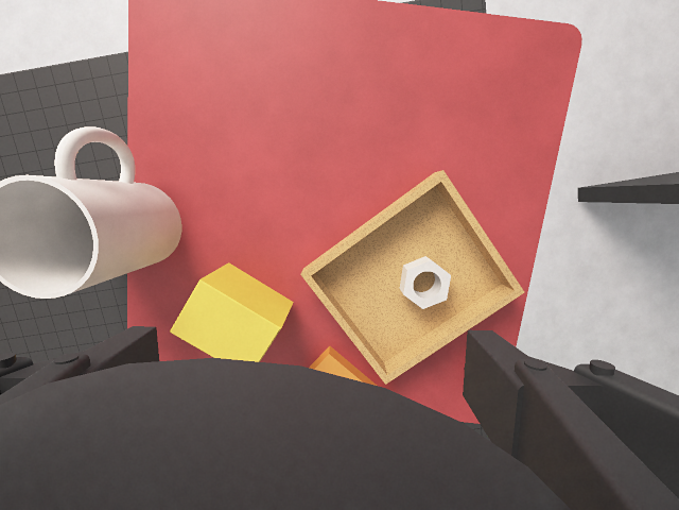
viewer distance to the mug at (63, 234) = 262 millimetres
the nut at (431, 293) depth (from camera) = 301 millimetres
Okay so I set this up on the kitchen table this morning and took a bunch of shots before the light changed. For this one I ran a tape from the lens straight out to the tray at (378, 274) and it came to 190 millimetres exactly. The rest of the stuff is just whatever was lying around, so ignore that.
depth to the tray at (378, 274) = 190 millimetres
